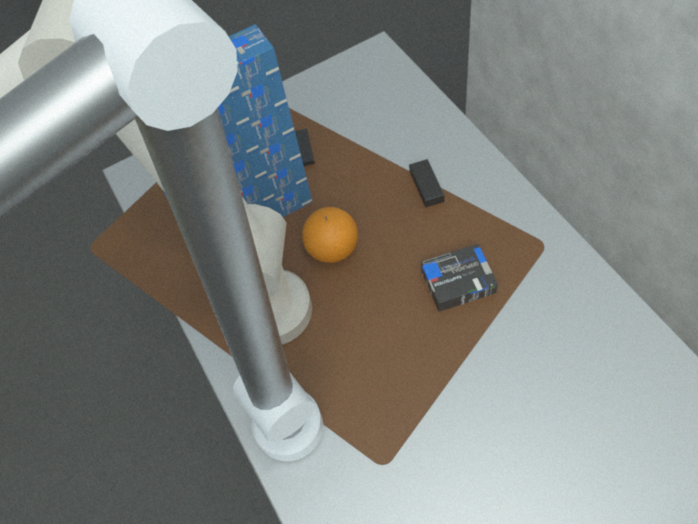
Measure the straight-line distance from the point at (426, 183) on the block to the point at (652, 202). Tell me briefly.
Somewhere around 41 centimetres.
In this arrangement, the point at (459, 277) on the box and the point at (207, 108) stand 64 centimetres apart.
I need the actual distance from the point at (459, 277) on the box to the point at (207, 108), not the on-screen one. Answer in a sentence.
It's 64 centimetres.
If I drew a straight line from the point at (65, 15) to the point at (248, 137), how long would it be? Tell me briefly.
Straight line: 41 centimetres.
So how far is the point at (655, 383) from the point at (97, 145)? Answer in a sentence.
I get 78 centimetres.
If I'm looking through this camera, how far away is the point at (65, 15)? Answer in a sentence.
That's 56 centimetres.
